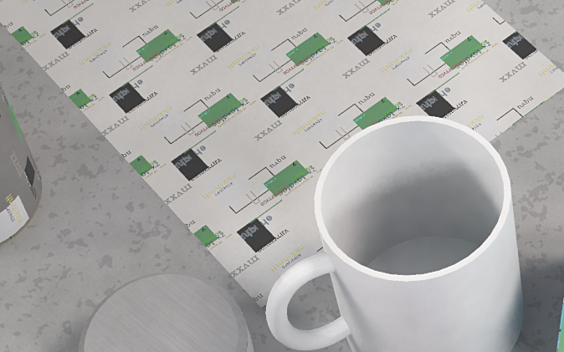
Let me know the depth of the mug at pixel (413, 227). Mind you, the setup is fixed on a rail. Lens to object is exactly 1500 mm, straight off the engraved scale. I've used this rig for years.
1500 mm.
